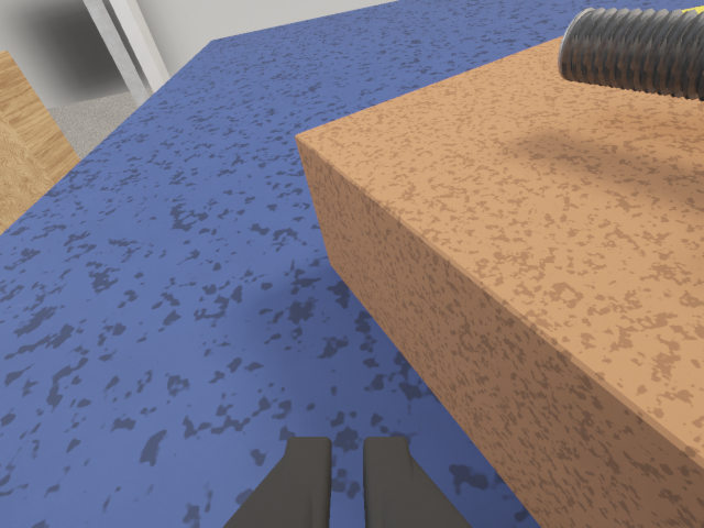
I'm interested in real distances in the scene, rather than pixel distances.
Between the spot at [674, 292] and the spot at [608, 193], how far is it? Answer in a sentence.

I'd say 3.6 centimeters.

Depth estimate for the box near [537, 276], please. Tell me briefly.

Roughly 8.6 centimeters.

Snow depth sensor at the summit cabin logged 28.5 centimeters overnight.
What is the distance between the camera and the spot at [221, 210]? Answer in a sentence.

It's roughly 28.8 centimeters from the lens.

